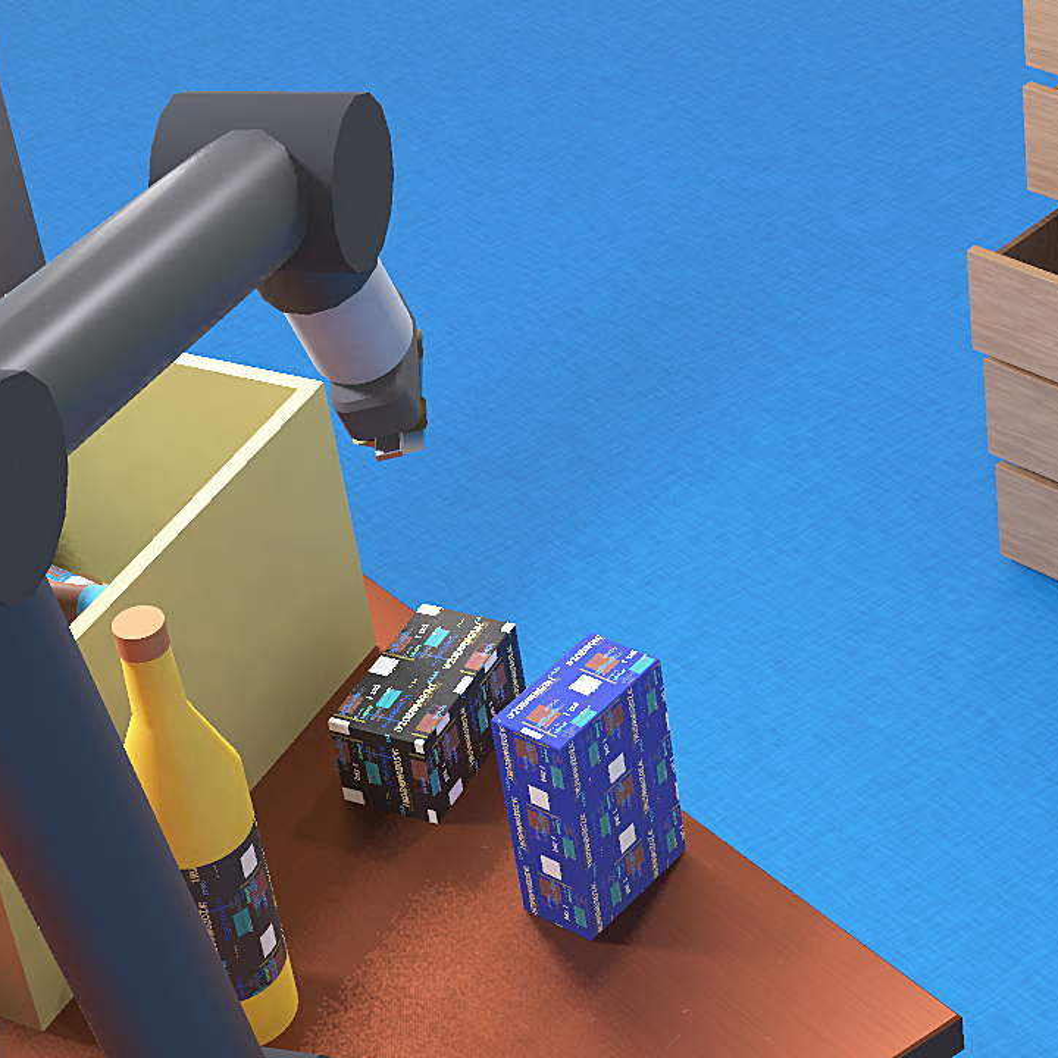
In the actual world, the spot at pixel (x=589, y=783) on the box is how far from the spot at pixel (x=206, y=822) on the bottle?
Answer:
0.24 metres
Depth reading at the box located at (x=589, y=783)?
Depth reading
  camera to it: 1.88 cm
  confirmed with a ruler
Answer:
Roughly 1.88 metres. The 1.88 cm figure must have the wrong number or unit.
